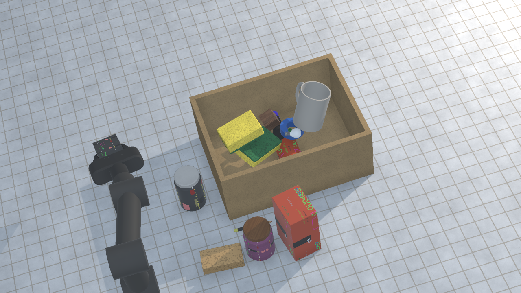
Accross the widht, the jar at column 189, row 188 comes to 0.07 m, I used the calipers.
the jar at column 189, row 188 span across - 0.07 m.
